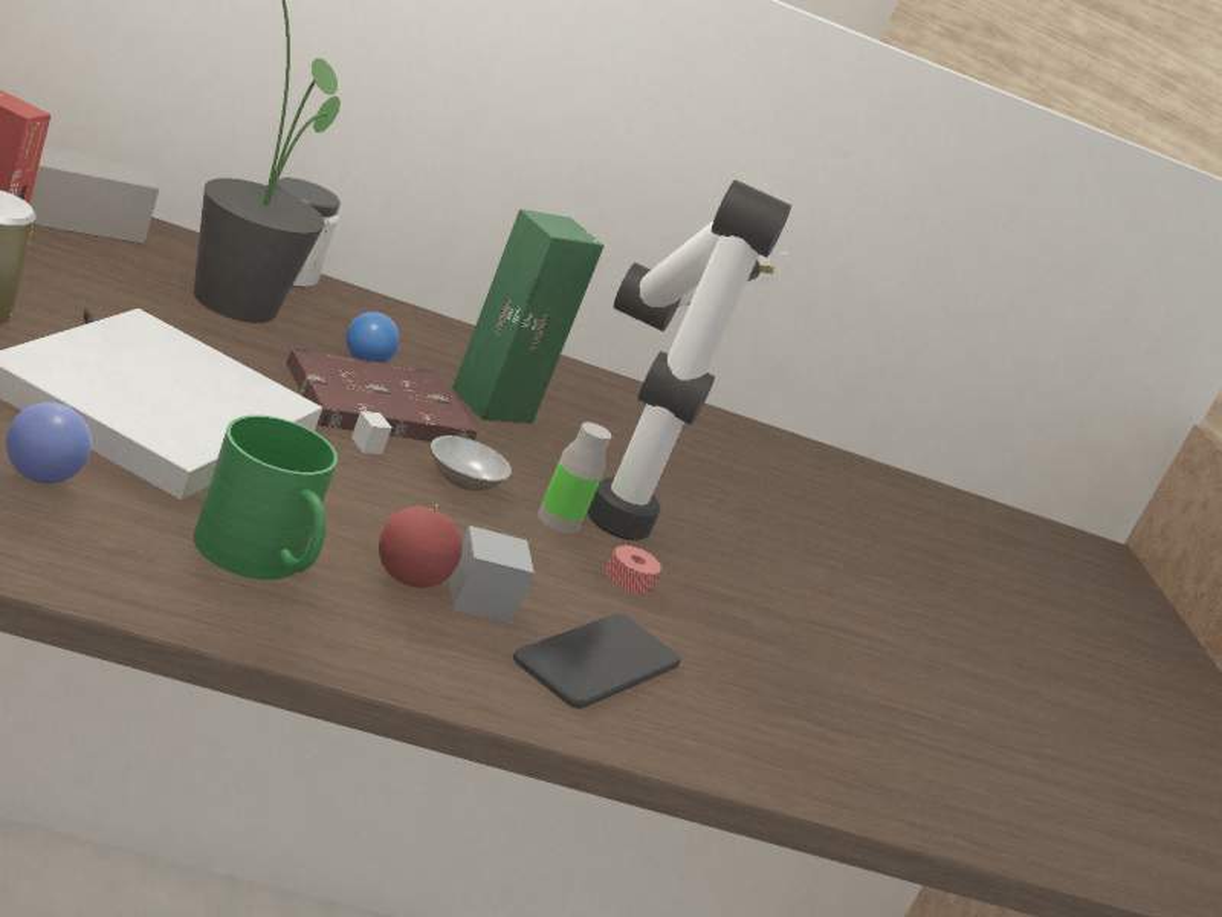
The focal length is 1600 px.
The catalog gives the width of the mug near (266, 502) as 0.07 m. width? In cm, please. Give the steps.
Physical size ~ 7.0 cm (your figure)
No estimate is needed, so the answer is 7.0 cm.
